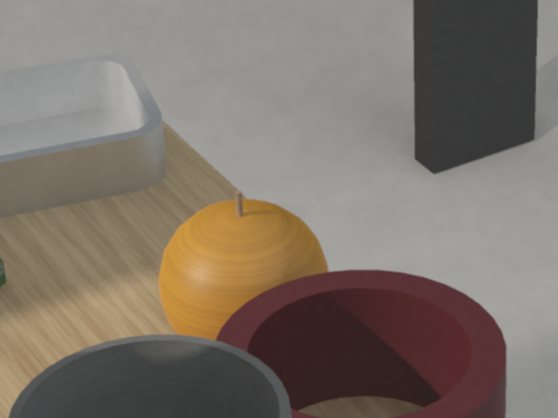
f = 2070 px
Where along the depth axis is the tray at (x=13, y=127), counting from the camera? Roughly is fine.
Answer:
93 cm
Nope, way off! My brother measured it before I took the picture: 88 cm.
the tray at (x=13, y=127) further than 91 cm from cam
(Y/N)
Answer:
N
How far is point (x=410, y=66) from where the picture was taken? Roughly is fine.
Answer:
251 cm
